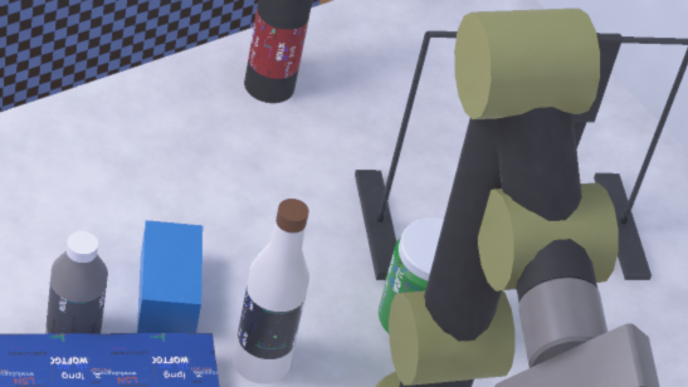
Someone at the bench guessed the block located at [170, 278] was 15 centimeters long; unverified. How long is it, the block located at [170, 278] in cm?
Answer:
12
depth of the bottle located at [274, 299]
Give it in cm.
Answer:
206
